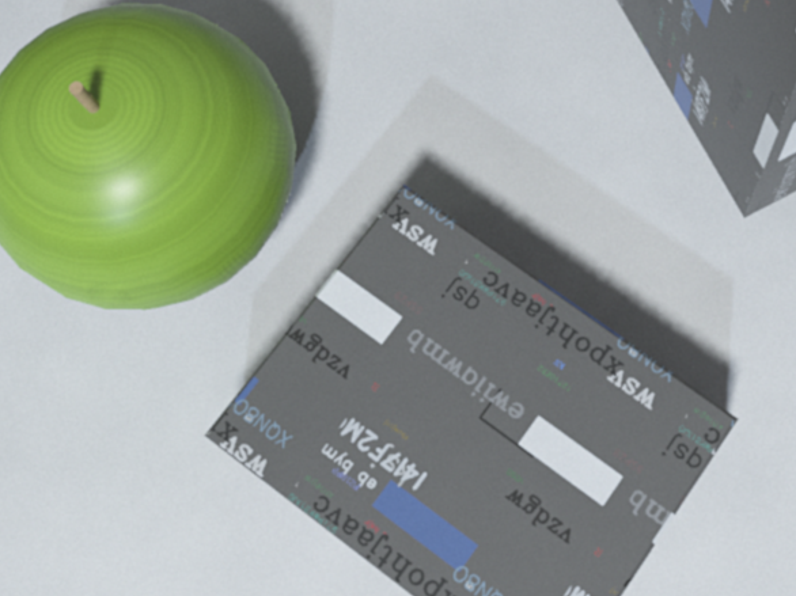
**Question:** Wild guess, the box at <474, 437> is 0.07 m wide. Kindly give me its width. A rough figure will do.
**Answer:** 0.08 m.

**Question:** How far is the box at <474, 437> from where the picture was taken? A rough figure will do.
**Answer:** 0.28 m.

